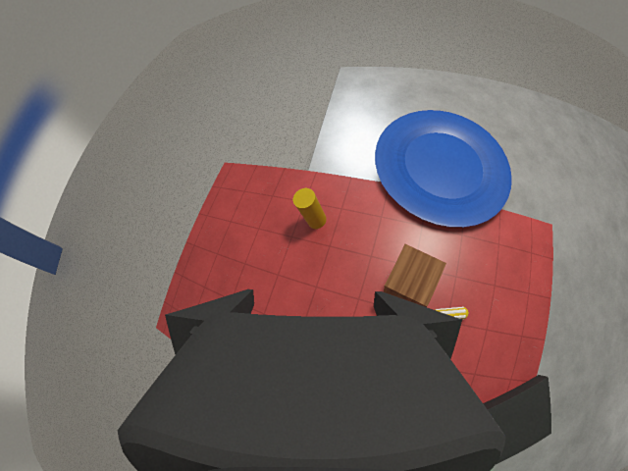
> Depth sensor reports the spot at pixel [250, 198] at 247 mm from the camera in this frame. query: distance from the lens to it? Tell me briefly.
The distance from the camera to the spot at pixel [250, 198] is 247 mm.
